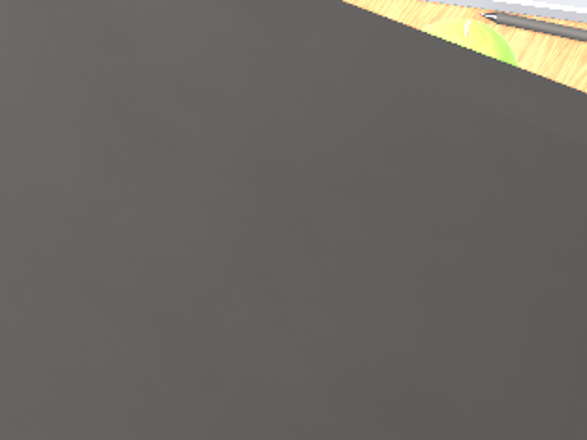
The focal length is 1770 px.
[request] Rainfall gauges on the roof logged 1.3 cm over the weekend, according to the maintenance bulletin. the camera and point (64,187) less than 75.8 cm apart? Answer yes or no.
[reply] yes
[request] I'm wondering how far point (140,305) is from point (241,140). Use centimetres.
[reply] 10.1 cm
